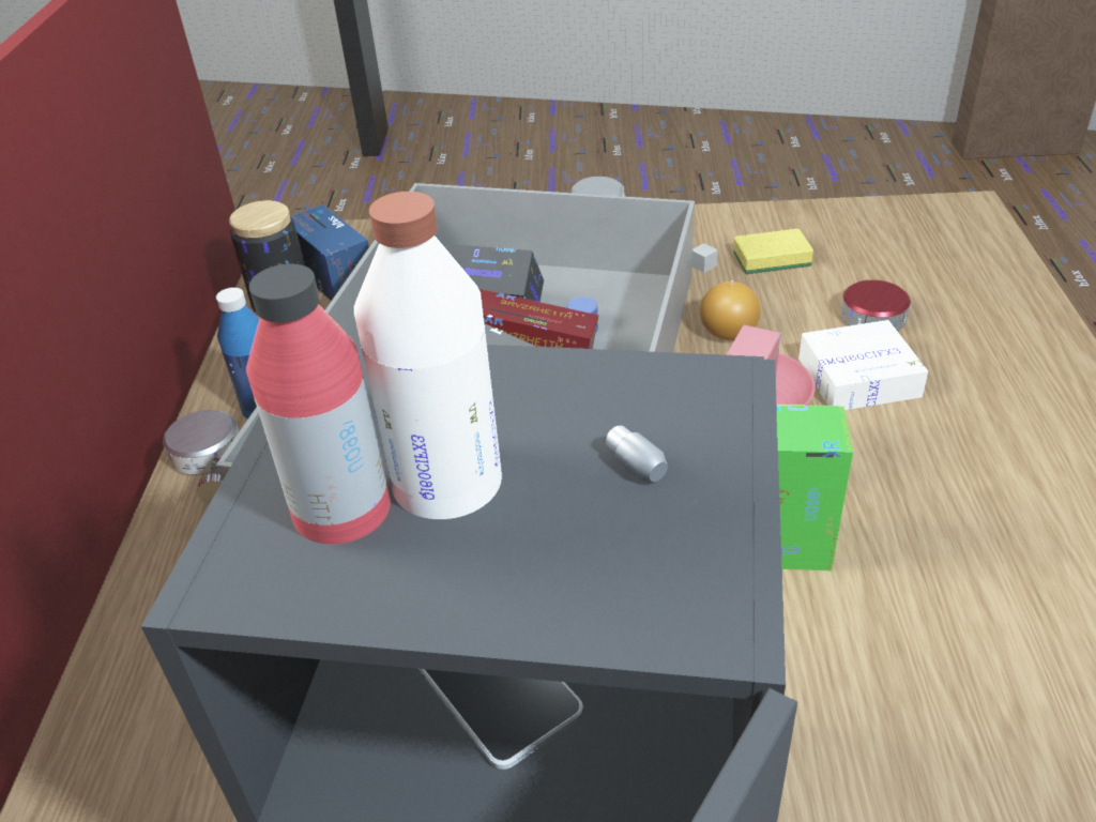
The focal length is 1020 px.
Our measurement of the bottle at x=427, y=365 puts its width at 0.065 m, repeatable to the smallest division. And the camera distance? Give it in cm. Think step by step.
True span = 6.5 cm, as given
Opposite edges: (366, 366), (485, 343)
Span in the image = √((485 − 366)² + (366 − 343)²) = 121 px
Distance from the camera = focal length × true span ÷ span in the image = 1020 × 6.5 ÷ 121 = 54.8 cm
